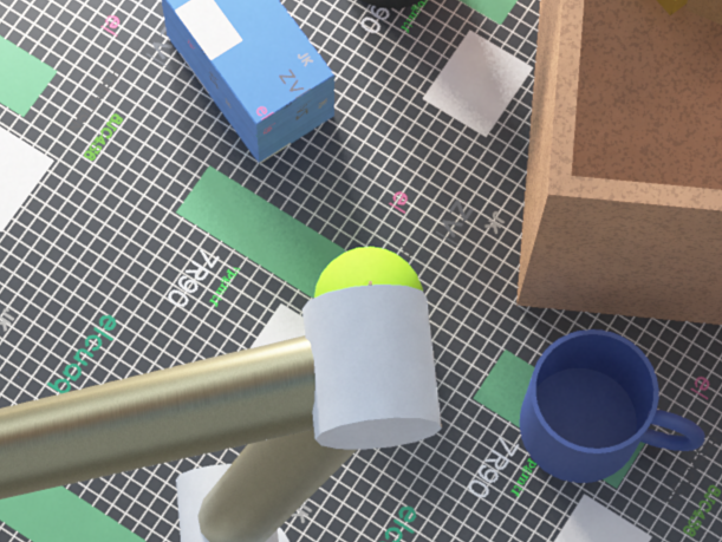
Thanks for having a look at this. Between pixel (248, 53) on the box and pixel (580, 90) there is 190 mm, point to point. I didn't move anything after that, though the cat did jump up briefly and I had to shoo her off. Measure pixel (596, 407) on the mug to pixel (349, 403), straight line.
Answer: I get 435 mm.
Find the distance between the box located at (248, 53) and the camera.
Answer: 1211 mm from the camera.
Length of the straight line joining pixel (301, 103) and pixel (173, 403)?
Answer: Straight line: 406 mm.
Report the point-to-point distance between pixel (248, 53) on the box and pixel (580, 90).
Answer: It comes to 190 mm.
